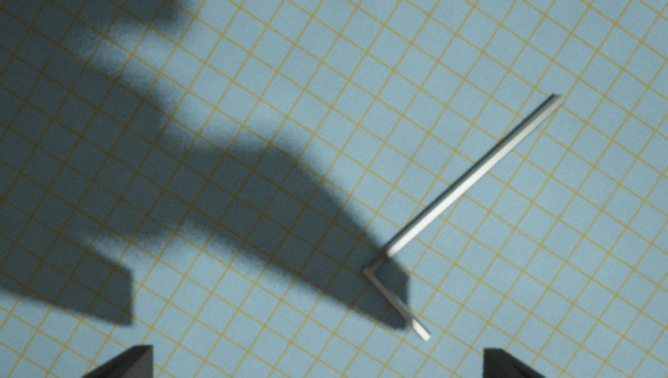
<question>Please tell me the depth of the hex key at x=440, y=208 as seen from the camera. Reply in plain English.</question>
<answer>It's 12.7 centimeters away.</answer>
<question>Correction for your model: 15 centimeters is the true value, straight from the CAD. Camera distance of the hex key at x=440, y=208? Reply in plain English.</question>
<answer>I'll go with the given 15 centimeters.</answer>
